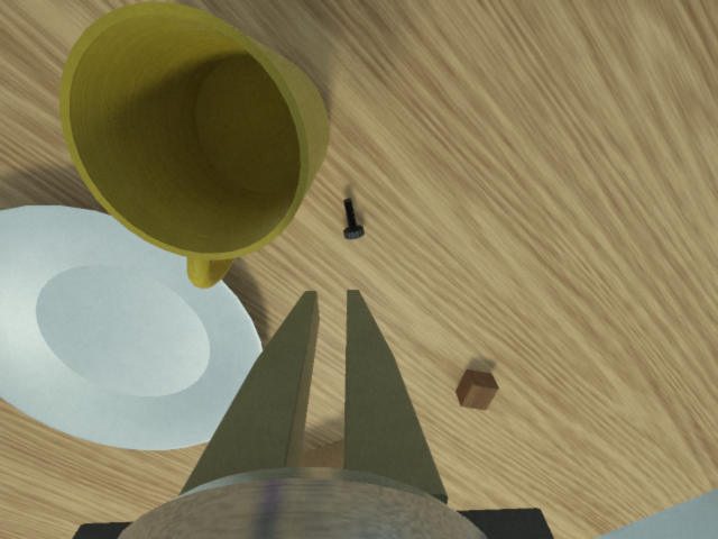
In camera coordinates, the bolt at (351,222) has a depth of 0.22 meters.
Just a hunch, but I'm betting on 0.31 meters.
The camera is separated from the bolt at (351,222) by 0.22 meters.
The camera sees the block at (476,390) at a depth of 0.28 meters.
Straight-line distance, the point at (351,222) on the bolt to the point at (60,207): 0.18 meters.
